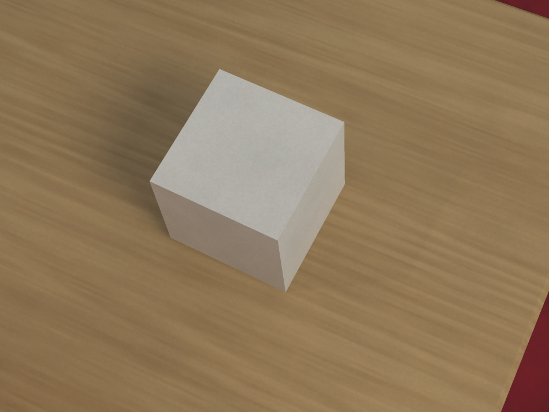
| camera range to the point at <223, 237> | 32.1 cm |
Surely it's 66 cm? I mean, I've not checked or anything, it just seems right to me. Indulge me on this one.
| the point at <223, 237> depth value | 32.1 cm |
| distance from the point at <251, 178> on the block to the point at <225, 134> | 1.6 cm |
